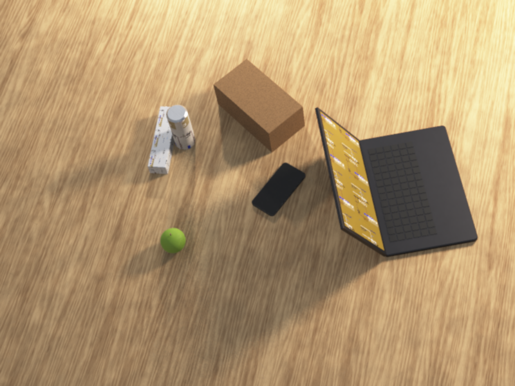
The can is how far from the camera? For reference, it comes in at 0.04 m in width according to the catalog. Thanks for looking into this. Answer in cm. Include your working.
Physical size = 4.0 cm (given)
Edge pixels: (171, 130), (190, 124)
Apparent size = √((190 - 171)² + (130 - 124)²) = 20 px
Focal length ≈ 980 px
Distance from the camera = focal length × physical size / apparent size = 980 × 4.0 / 20 = 196.0 cm
